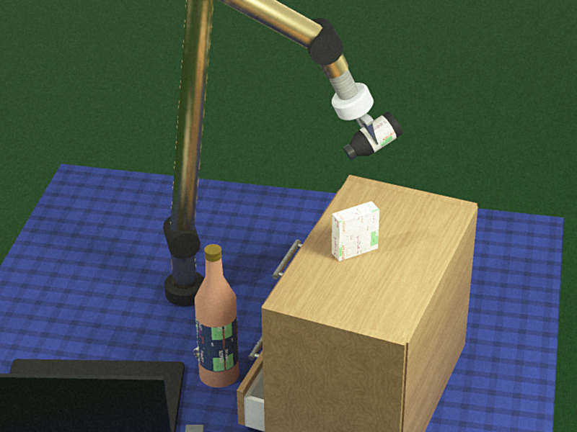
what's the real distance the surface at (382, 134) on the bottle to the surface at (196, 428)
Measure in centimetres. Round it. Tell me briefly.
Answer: Roughly 68 cm.
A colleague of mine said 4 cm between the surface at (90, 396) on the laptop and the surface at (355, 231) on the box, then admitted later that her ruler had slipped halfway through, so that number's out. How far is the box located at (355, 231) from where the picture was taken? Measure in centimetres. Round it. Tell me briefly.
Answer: About 229 cm from the camera.
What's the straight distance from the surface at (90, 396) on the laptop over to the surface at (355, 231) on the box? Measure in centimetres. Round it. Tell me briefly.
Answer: Looks like 53 cm.
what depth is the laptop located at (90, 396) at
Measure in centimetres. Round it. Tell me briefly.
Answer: 229 cm, roughly.
